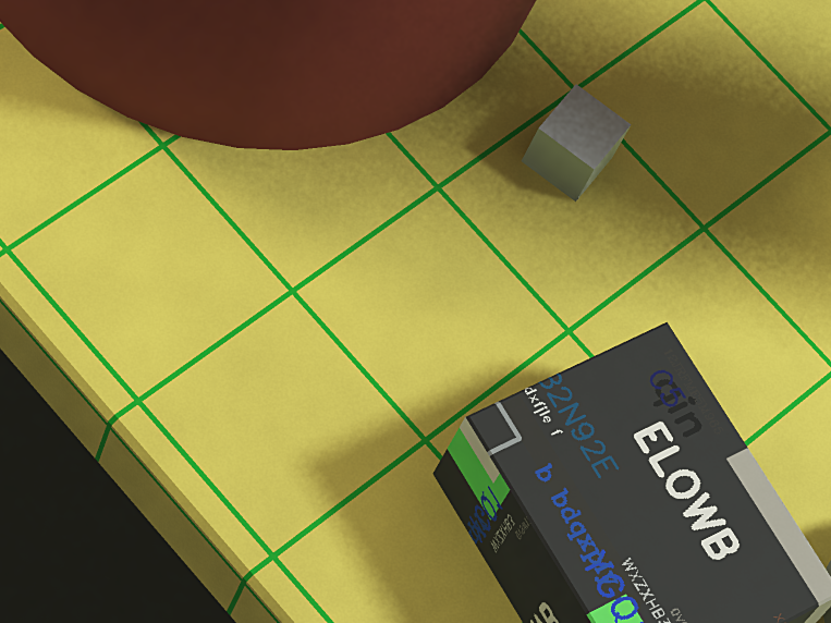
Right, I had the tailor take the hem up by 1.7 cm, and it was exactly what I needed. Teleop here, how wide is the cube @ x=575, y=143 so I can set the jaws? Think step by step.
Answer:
Depth ≈ 100.2 cm
Opposite edges: (545, 120), (606, 165)
Apparent size = √((606 − 545)² + (165 − 120)²) = 76 px
Focal length ≈ 3360 px
True size = depth × apparent size ÷ focal length = 100.2 × 76 ÷ 3360 = 2.3 cm
